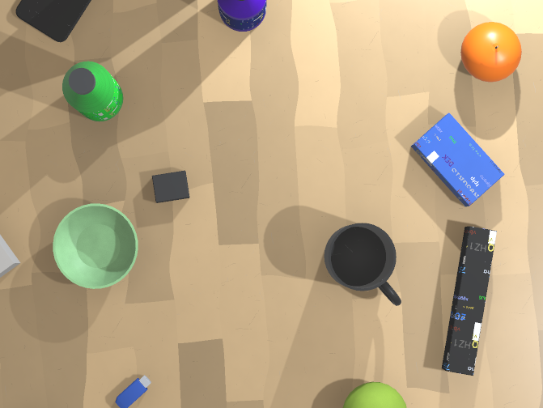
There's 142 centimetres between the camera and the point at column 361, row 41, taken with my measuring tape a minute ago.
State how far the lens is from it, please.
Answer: 142 centimetres
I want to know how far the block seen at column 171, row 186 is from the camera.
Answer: 140 centimetres
